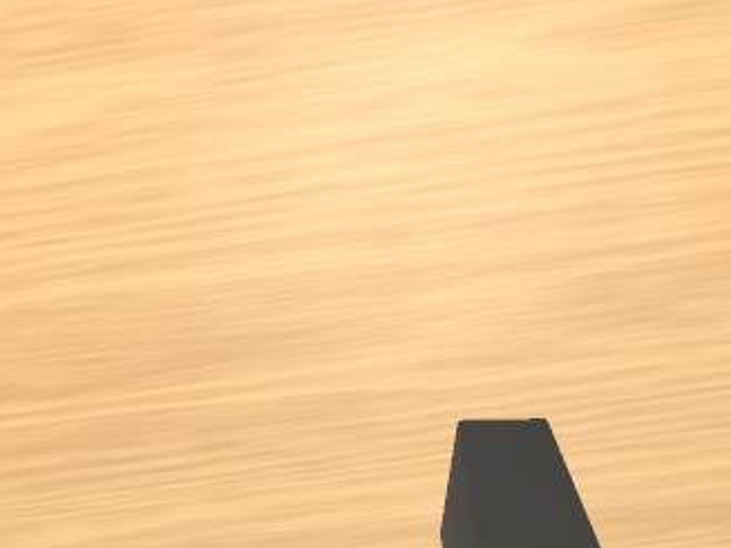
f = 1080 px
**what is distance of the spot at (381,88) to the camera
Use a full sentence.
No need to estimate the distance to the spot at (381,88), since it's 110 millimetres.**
The camera sees the spot at (381,88) at a depth of 110 millimetres.

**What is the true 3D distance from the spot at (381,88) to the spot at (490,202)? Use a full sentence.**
In the real scene, the spot at (381,88) and the spot at (490,202) are separated by 19 millimetres, point to point.

